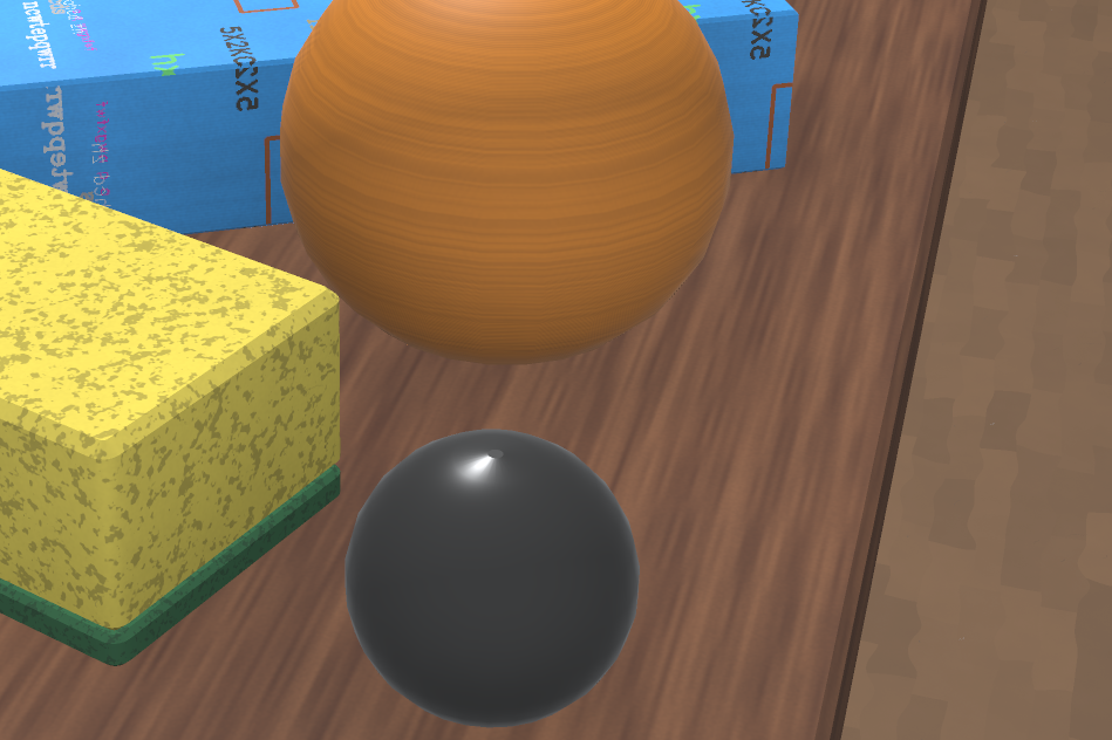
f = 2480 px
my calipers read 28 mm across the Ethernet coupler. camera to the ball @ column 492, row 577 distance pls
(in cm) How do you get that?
True size ≈ 4.2 cm
Edges: (346, 577), (639, 577)
Size in the image = 639 − 346 = 293 px
Distance = focal length × true size / size in the image = 2480 × 4.2 / 293 = 35.5 cm
